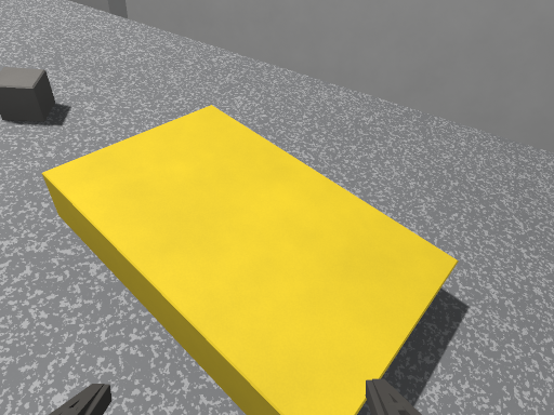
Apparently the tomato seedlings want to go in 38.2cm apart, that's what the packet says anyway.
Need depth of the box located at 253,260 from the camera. Around 18.9cm.
